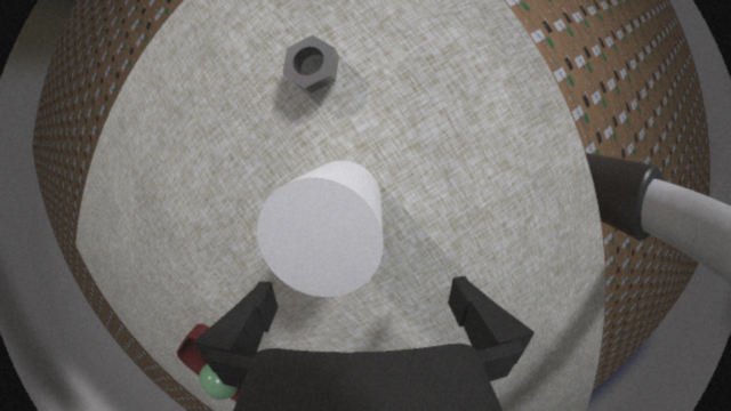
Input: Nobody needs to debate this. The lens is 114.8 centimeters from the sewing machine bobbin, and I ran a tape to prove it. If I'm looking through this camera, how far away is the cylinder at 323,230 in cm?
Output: I'd estimate 9.5 centimeters.
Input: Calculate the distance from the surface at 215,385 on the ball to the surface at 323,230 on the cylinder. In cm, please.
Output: It's about 27.7 centimeters.
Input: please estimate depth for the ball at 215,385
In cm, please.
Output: Approximately 18.9 centimeters.
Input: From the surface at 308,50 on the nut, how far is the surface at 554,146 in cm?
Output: They're about 19.7 centimeters apart.
